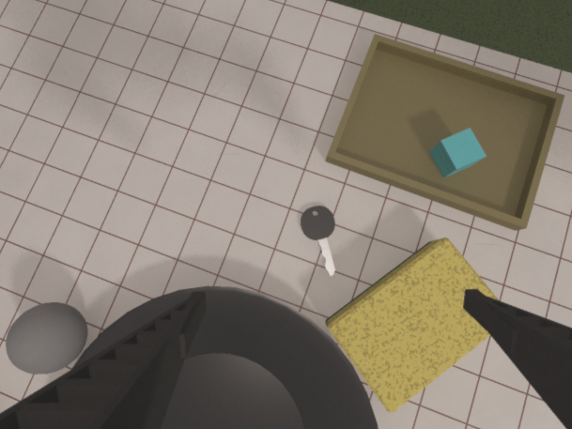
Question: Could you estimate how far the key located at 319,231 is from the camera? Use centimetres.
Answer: 24.8

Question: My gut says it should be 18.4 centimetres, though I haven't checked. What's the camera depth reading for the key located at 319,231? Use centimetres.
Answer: 24.8

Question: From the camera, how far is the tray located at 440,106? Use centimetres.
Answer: 26.1

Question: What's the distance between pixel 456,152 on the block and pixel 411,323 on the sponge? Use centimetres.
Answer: 11.3

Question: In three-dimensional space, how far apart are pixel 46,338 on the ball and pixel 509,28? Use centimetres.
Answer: 138.2

